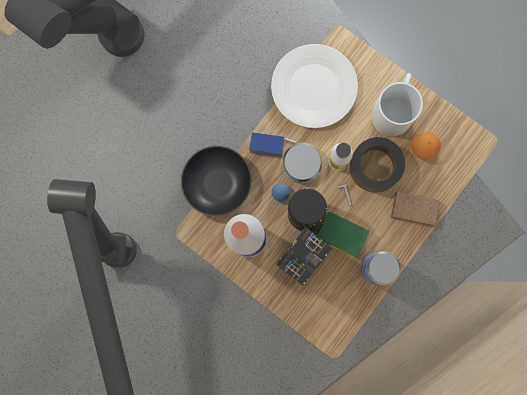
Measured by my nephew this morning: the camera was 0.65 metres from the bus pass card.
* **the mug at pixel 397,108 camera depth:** 1.43 metres
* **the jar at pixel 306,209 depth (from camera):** 1.26 metres
